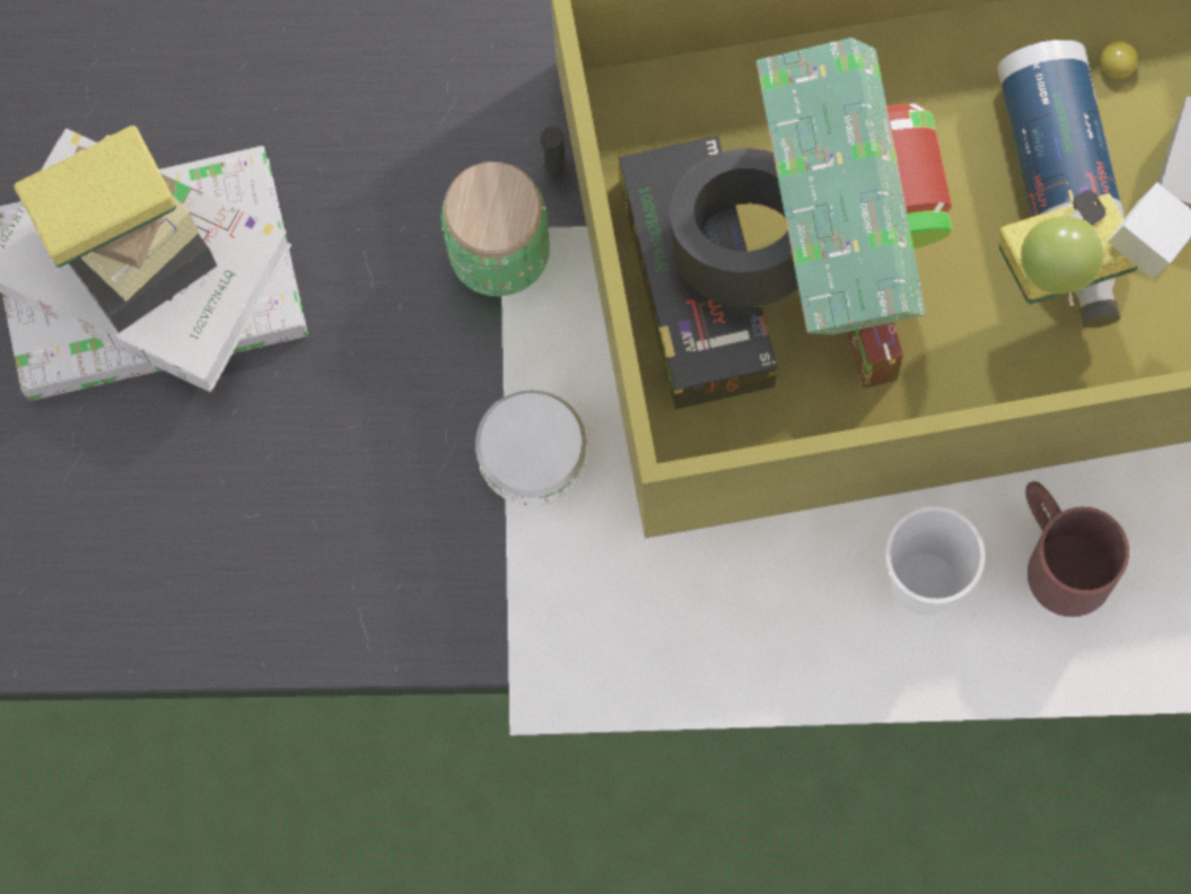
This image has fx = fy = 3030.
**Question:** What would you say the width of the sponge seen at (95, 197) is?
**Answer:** Around 0.1 m across.

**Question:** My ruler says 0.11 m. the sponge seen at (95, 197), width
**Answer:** It's 0.11 m, as stated.

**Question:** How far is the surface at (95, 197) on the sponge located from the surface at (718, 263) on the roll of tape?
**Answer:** I get 0.52 m.

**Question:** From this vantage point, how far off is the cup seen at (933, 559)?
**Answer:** 2.64 m from the camera.

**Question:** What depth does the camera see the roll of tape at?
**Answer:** The camera is 2.56 m from the roll of tape.

